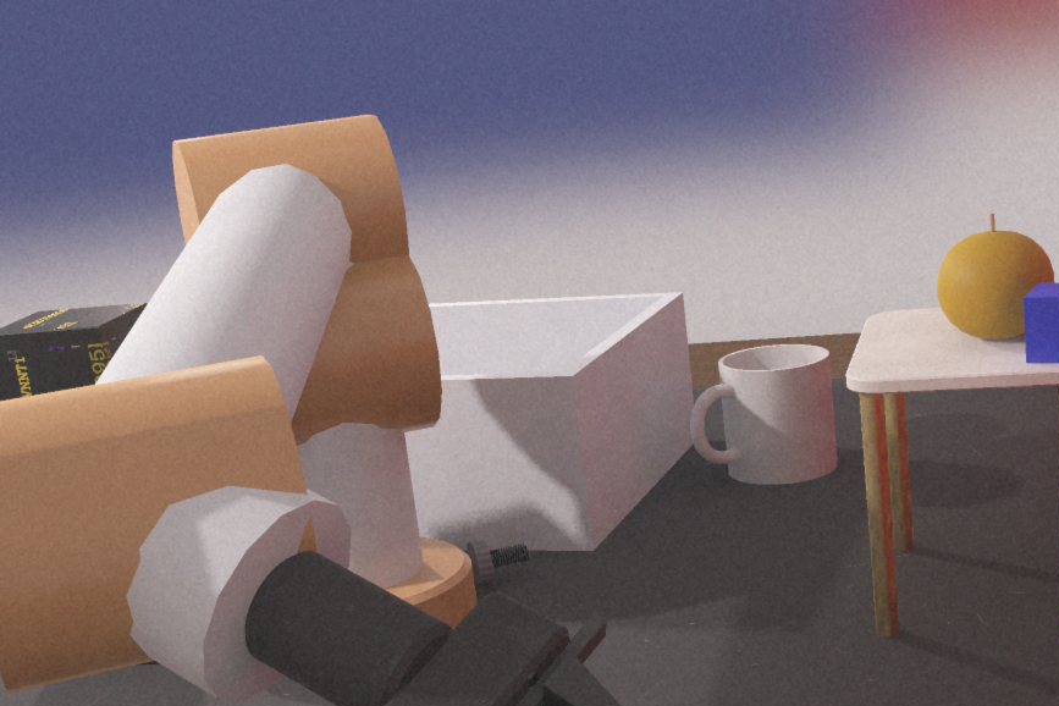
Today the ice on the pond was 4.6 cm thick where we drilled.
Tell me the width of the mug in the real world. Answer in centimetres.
Around 10 cm
